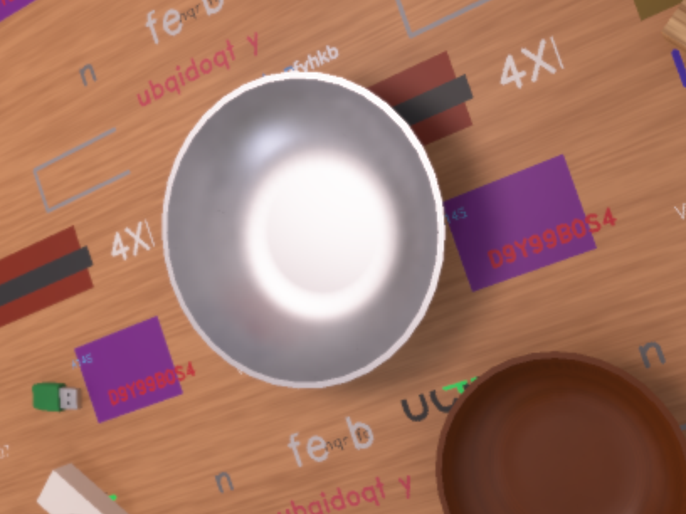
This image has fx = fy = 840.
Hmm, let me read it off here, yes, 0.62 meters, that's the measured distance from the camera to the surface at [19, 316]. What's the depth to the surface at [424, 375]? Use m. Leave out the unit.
0.49
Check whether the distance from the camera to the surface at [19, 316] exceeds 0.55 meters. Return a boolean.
true
